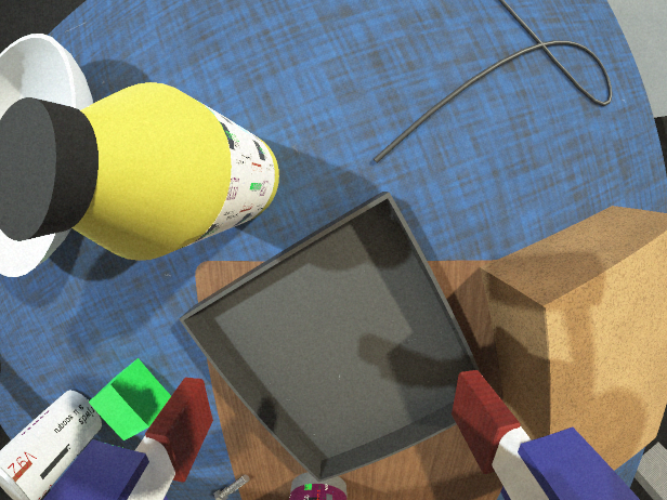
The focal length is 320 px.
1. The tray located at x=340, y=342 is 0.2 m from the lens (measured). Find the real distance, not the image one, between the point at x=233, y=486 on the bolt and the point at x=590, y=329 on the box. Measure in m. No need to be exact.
0.3 m.
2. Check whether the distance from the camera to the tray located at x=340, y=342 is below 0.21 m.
Yes.
